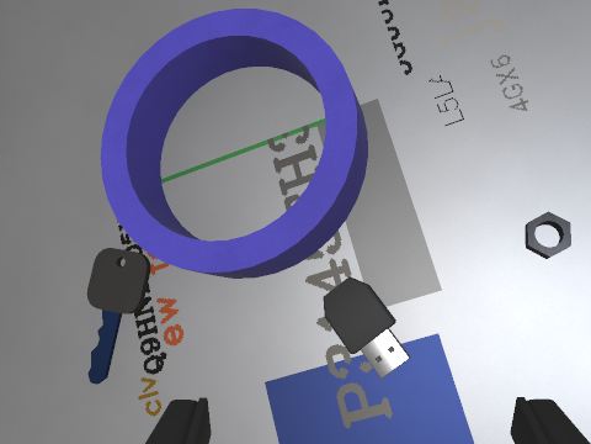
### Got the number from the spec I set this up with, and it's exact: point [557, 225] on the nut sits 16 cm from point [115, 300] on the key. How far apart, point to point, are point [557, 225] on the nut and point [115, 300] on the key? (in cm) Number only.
16

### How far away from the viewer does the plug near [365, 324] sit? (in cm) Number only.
17

